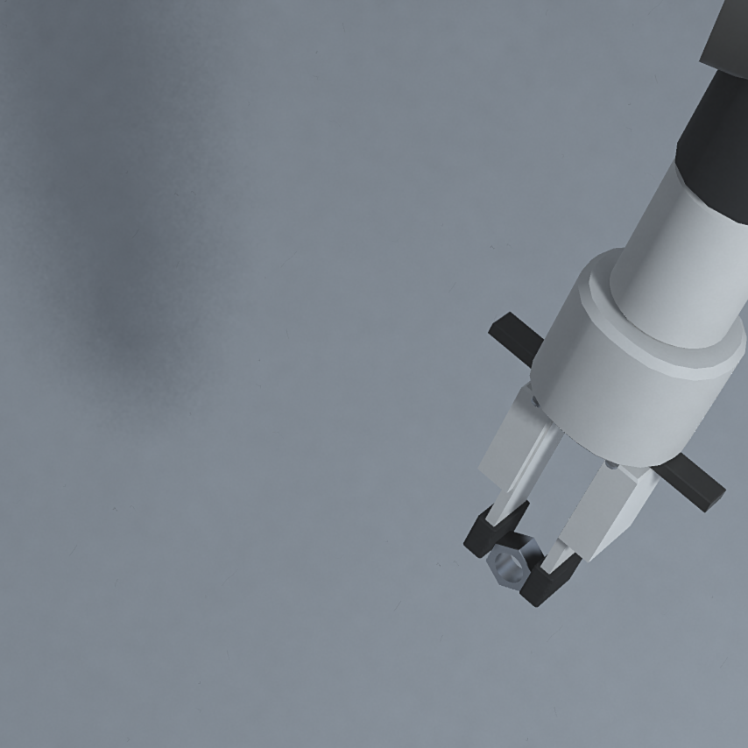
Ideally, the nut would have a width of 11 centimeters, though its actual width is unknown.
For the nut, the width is 1.7 centimeters.
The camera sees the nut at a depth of 83.6 centimeters.
